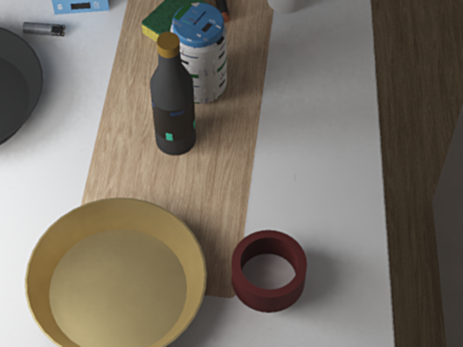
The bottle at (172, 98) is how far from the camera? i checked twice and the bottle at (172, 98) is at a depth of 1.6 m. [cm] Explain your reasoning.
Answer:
Depth = 160.0 cm (given)
So the depth is 160.0 cm.
